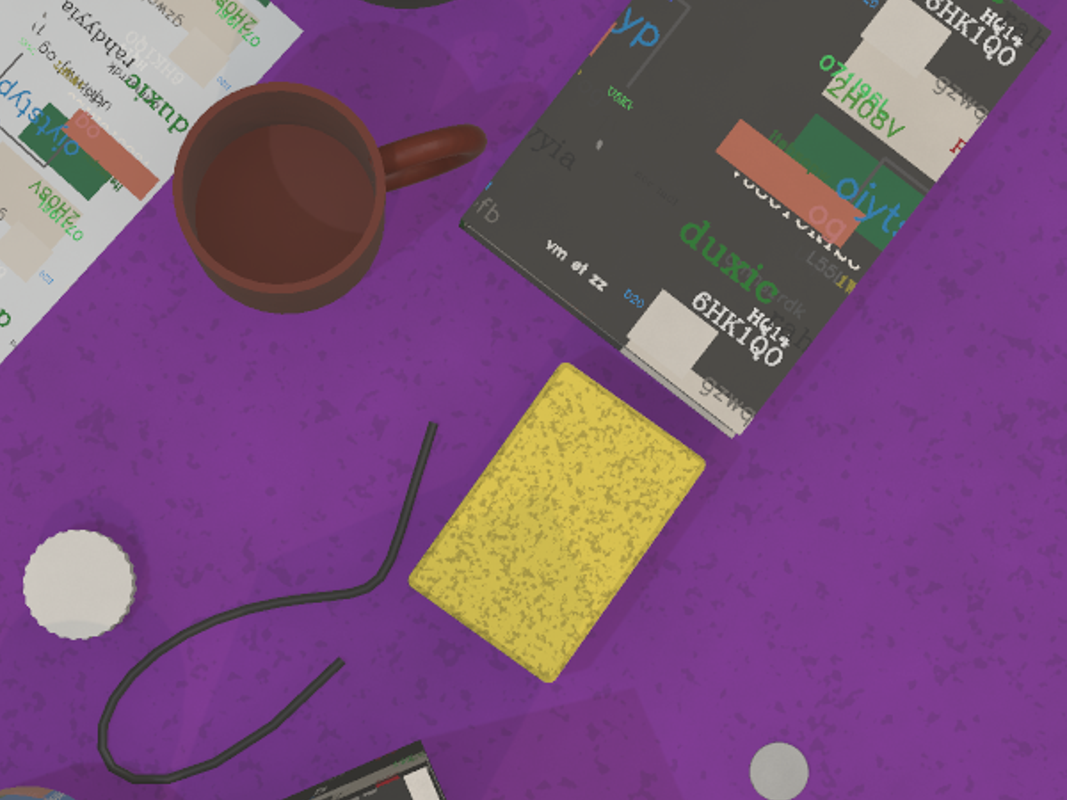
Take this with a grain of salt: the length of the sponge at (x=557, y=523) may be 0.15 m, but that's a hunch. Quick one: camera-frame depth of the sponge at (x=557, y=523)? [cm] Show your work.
Physical size ≈ 9.1 cm
Edge pixels: (477, 634), (636, 411)
Apparent size = √((636 - 477)² + (634 - 411)²) = 274 px
Focal length ≈ 3970 px
Distance = focal length × physical size / apparent size = 3970 × 9.1 / 274 = 131.9 cm
